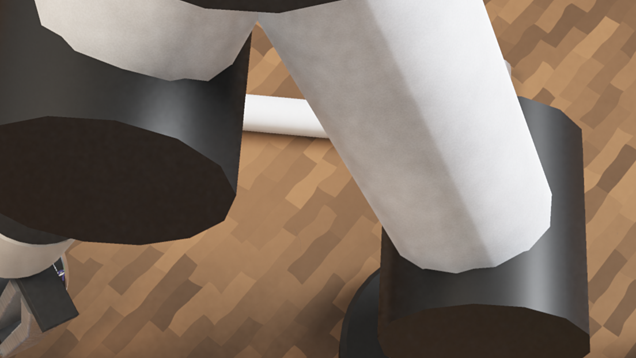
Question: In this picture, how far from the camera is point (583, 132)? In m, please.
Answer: 0.968

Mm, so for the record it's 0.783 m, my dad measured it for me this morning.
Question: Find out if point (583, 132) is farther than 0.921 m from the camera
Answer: No.

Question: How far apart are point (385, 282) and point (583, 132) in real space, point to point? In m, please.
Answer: 0.261

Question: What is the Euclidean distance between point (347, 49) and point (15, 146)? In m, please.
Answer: 0.103

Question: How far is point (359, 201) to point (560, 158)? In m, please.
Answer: 0.212

